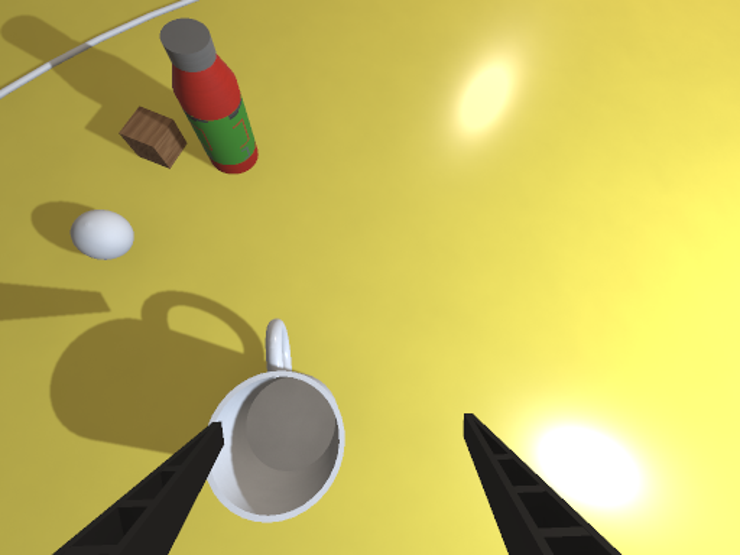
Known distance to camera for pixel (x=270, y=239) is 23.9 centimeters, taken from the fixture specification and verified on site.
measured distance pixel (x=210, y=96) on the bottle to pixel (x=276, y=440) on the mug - 20 centimeters.
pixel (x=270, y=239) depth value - 23.9 centimeters.
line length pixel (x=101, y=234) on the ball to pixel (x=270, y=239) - 9.6 centimeters.
